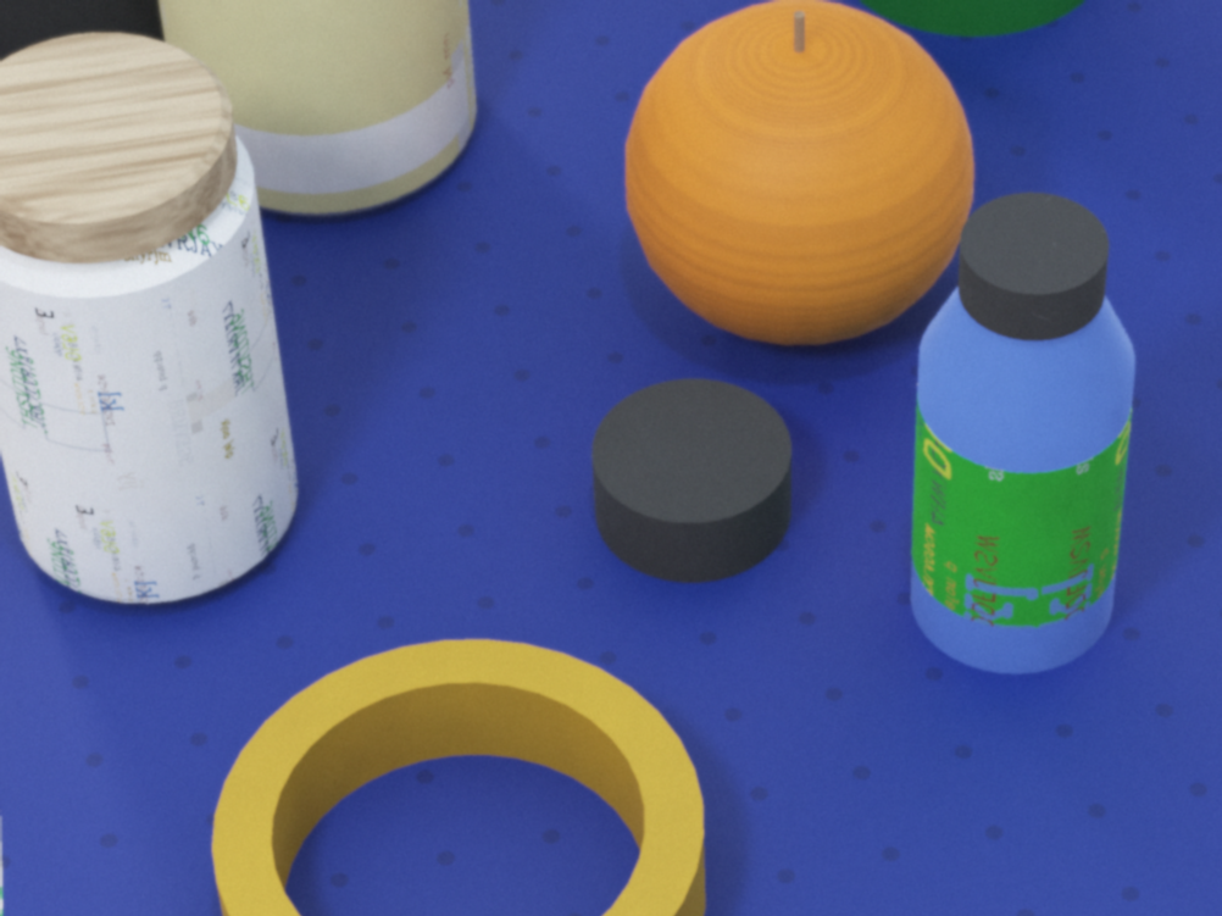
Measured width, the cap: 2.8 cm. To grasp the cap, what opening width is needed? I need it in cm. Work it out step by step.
Actual size ≈ 2.8 cm, as given
No estimate is needed, so the answer is 2.8 cm.
